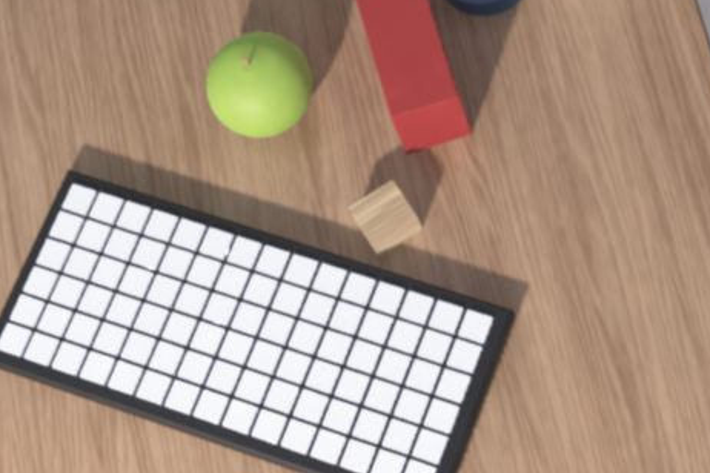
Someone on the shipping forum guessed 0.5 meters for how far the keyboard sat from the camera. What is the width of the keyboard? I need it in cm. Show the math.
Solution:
Depth ≈ 128.6 cm
Opposite edges: (211, 440), (282, 237)
Size in the image = √((282 − 211)² + (440 − 237)²) = 215 px
Focal length ≈ 2140 px
Real size = depth × size in the image ÷ focal length = 128.6 × 215 ÷ 2140 = 12.9 cm
